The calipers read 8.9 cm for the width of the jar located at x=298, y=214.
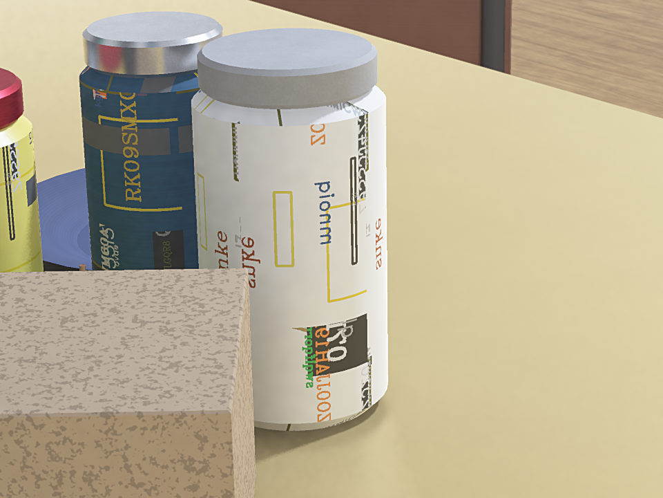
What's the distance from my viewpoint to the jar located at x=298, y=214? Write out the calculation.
Real span = 8.9 cm (as stated)
Endpoints: (198, 230), (386, 228)
Span in pixels = sqrt((386 - 198)^2 + (230 - 228)^2) = 188 px
Focal length: about 1820 px
Depth = focal length * real span / span in pixels = 1820 * 8.9 / 188 = 86.2 cm
